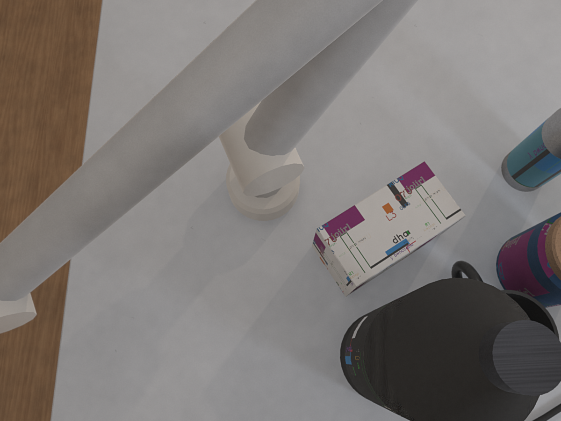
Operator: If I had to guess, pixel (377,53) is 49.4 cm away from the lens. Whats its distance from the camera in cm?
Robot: around 60.5 cm
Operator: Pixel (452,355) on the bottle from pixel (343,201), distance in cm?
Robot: around 31.8 cm
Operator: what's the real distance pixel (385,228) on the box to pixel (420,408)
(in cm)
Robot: around 21.4 cm
